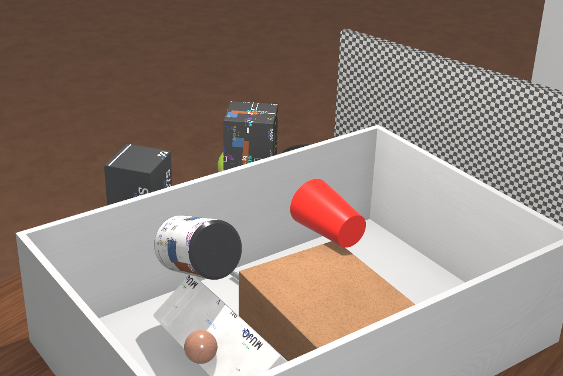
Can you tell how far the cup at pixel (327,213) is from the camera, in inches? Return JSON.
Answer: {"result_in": 49.8}
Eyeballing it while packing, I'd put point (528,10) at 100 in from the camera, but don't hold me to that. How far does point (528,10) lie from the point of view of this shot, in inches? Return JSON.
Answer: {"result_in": 188.4}
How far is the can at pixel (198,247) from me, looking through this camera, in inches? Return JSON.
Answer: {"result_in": 43.8}
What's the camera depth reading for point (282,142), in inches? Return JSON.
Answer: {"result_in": 131.4}
